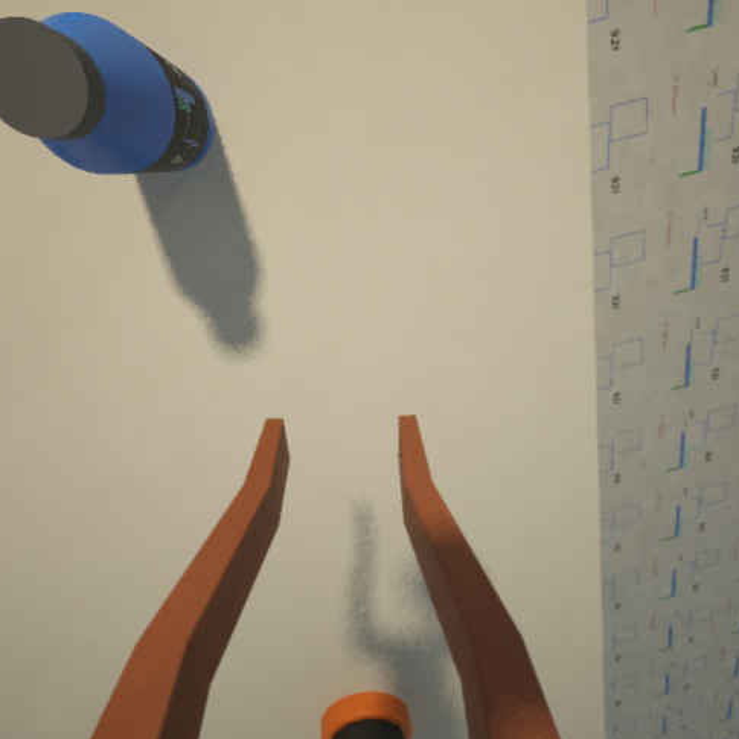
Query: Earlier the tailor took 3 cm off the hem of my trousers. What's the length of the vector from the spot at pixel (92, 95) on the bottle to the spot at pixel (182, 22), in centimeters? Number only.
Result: 13.8
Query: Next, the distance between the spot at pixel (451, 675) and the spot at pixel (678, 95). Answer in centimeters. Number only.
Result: 128.1
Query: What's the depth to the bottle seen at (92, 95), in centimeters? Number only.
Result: 14.3
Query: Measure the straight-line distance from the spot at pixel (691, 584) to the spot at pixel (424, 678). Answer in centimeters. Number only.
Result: 178.2
